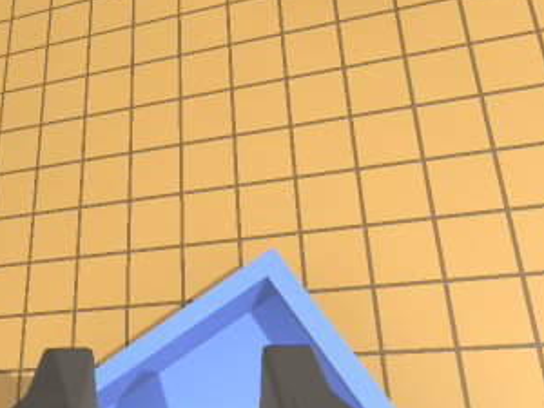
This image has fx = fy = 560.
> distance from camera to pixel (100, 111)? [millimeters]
240
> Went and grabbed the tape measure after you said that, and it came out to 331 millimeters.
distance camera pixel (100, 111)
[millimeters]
331
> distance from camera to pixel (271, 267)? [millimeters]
242
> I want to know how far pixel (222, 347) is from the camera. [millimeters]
262
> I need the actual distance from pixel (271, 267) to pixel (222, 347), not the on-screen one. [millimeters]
50
